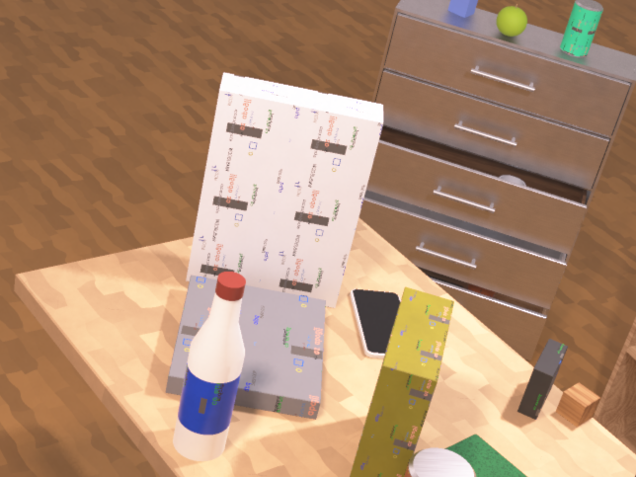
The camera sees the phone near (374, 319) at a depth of 1.66 m.
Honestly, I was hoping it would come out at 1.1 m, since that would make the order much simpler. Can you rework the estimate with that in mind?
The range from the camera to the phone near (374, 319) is 1.66 m.
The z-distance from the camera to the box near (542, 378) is 1.53 m.
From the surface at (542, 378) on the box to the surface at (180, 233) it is 1.8 m.
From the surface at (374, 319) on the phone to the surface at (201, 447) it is 0.39 m.
